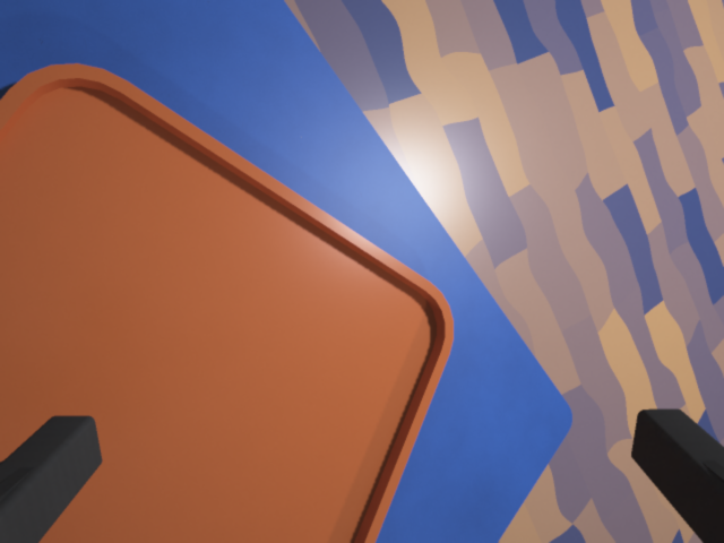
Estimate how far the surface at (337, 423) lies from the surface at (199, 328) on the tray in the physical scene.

approximately 3.8 inches

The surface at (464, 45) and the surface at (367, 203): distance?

approximately 5.8 inches

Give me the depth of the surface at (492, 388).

approximately 13.4 inches

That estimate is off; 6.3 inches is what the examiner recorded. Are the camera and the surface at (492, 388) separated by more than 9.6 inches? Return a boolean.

false

